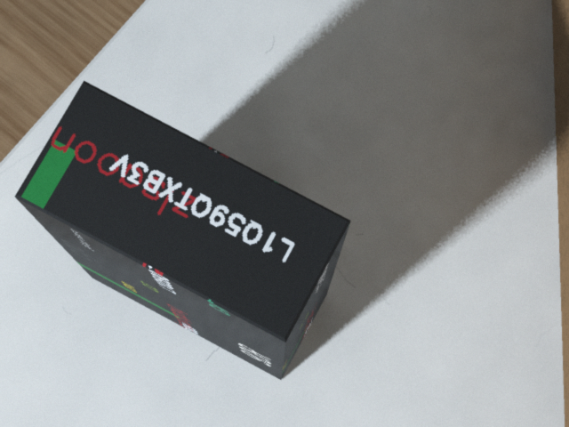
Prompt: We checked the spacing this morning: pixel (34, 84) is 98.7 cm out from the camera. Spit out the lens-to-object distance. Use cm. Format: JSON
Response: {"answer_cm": 98.7}

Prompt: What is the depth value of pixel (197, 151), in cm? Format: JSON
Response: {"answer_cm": 24.3}

